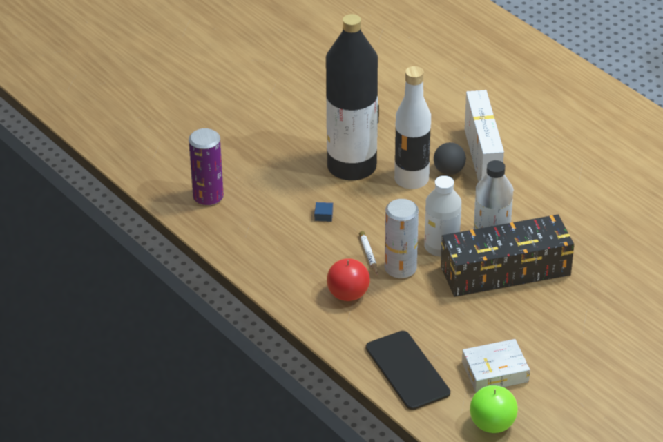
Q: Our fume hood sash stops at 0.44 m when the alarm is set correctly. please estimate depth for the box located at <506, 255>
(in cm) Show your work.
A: Real span ≈ 10.0 cm
Edges: (502, 224), (513, 285)
Apparent span = √((513 - 502)² + (285 - 224)²) = 62 px
Focal length ≈ 1860 px
Distance = focal length · real span / apparent span = 1860 · 10.0 / 62 = 300.0 cm
